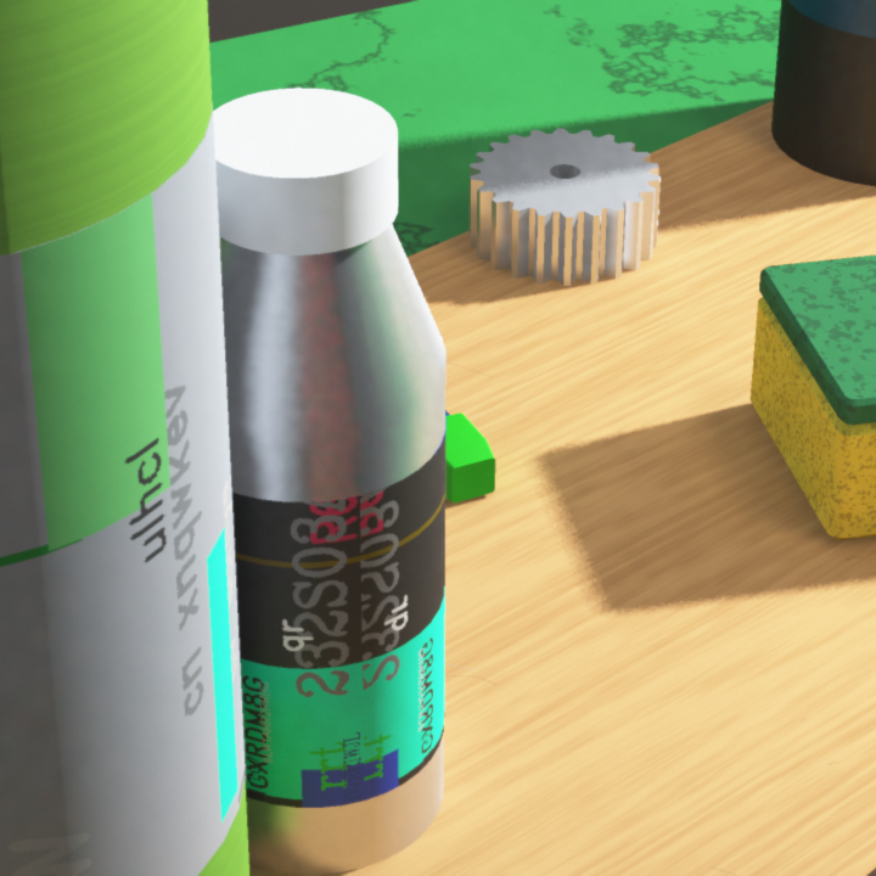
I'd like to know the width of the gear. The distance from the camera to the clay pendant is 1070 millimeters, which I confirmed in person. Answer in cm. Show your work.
Distance from the camera ≈ 62.5 cm
Edge pixels: (470, 207), (658, 207)
Size in pixels = 658 - 470 = 188 px
Focal length ≈ 2650 px
Real size = distance from the camera × size in pixels / focal length = 62.5 × 188 / 2650 = 4.4 cm
